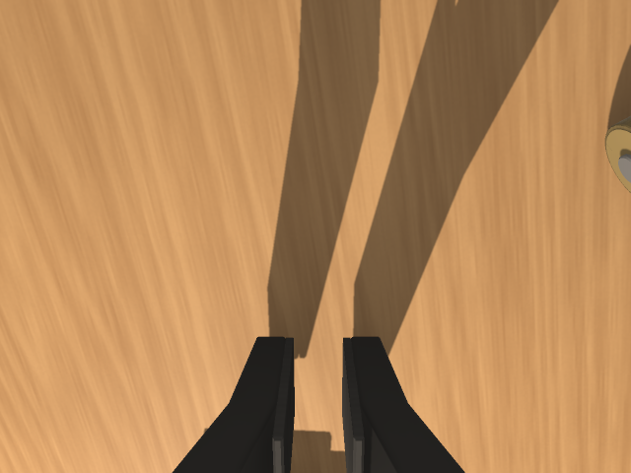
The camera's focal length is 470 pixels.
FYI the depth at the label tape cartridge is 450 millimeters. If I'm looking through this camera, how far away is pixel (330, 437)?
It's about 119 millimeters away.

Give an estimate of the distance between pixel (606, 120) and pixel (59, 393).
About 140 millimeters.

